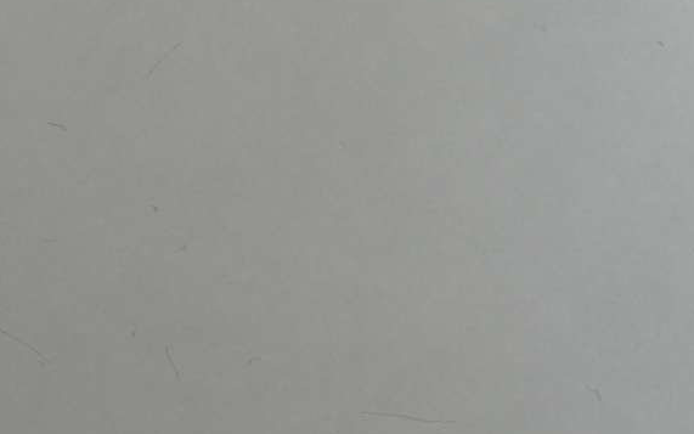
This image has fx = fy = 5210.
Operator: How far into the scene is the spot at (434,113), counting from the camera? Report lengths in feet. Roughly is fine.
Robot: 6 feet
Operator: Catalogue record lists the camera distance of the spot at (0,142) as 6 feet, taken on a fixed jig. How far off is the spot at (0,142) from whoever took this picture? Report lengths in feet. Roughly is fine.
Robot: 6 feet
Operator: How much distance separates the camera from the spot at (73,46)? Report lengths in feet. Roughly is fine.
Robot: 6 feet
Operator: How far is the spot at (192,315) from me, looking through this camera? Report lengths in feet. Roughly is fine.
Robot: 6 feet
